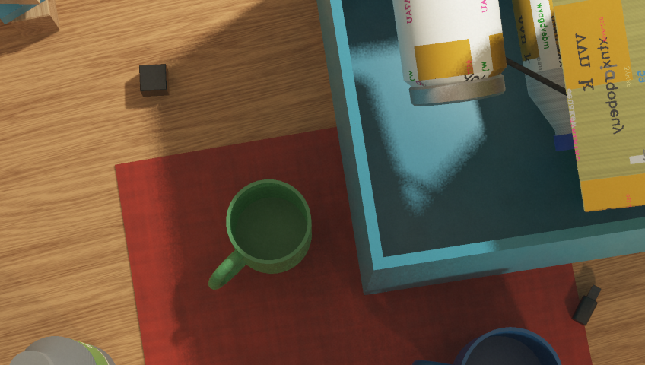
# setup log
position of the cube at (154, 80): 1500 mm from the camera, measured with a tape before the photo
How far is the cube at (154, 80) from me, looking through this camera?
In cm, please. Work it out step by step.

Distance = 150.0 cm (given)
Answer: 150.0 cm
